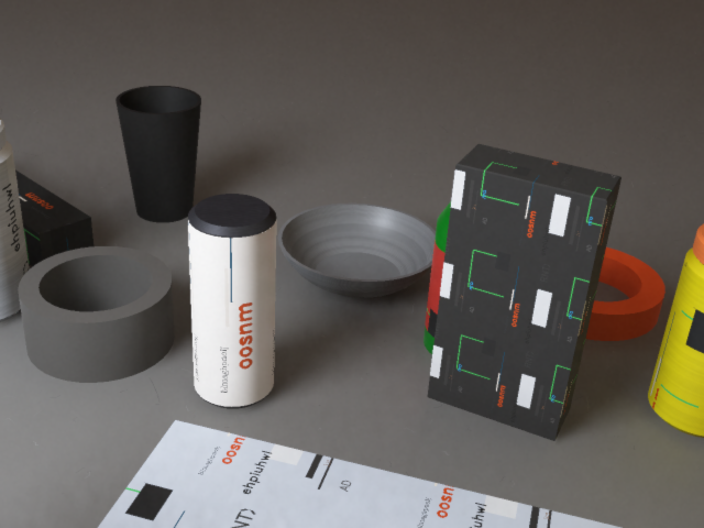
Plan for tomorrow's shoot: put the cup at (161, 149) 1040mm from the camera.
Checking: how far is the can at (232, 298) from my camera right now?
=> ~544mm
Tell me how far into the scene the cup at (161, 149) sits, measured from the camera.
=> ~767mm
